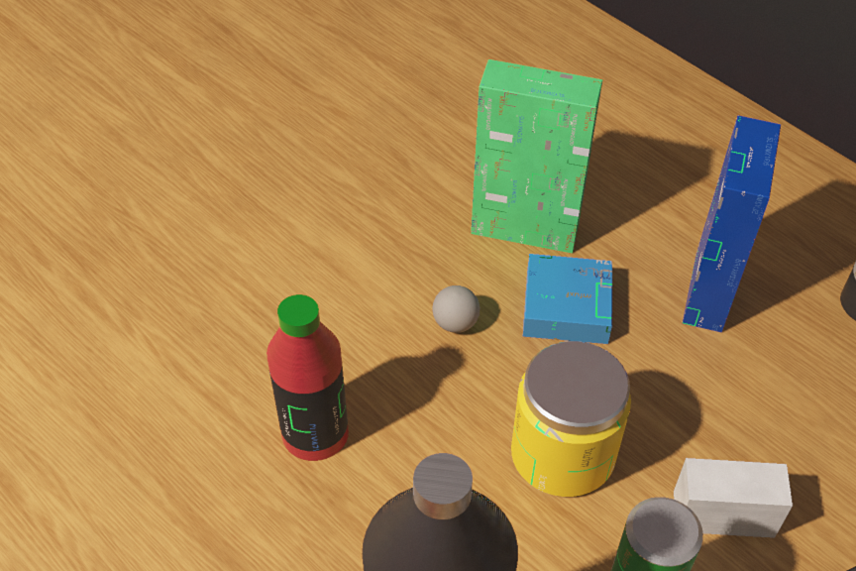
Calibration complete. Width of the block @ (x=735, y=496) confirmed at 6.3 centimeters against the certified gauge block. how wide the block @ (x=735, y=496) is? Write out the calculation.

Physical size = 6.3 cm (given)
There's nothing to calculate: the width is 6.3 cm.
